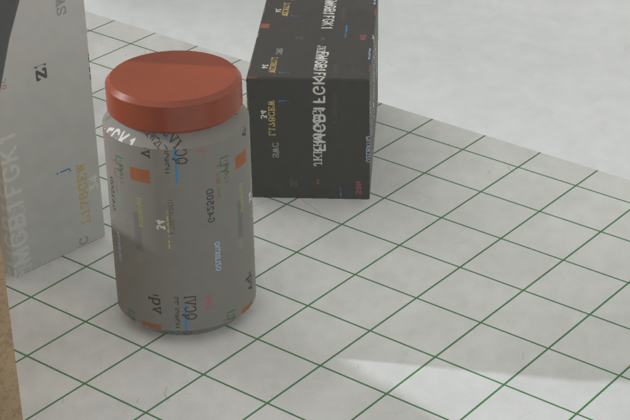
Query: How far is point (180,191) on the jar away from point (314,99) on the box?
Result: 5.8 inches
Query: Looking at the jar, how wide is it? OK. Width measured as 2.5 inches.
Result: 2.5 inches
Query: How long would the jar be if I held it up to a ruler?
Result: 5 inches
